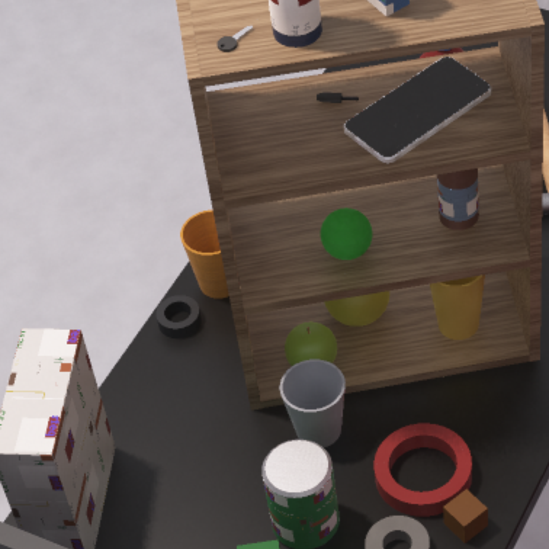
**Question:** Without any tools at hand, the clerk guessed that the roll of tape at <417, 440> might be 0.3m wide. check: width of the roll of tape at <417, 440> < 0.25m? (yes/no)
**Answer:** Yes.

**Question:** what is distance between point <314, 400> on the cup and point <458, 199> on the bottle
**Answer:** 0.29m.

